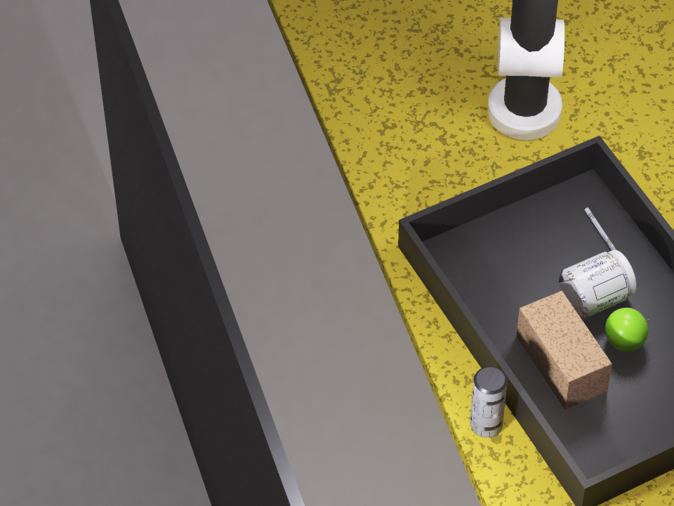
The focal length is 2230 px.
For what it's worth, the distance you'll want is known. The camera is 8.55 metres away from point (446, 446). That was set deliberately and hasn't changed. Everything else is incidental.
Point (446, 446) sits 8.55 metres from the camera.
